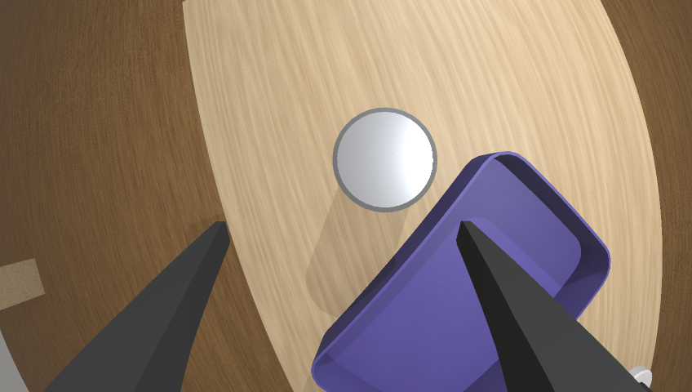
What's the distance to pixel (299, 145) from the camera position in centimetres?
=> About 32.6 cm.
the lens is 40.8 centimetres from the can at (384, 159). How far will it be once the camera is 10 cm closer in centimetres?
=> 30.8 cm.
